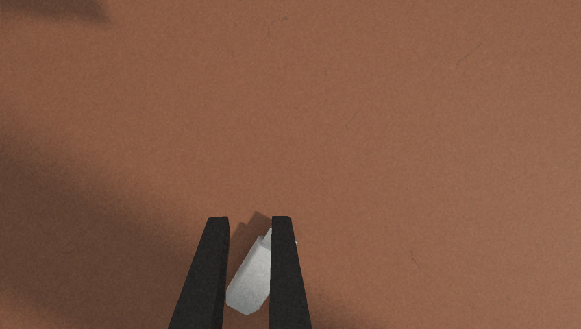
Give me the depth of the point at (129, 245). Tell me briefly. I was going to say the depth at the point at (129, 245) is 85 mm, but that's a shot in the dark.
Relative to the camera, the point at (129, 245) sits at a depth of 214 mm.
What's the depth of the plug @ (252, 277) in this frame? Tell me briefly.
The plug @ (252, 277) is at a depth of 202 mm.
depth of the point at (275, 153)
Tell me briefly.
The camera sees the point at (275, 153) at a depth of 189 mm.
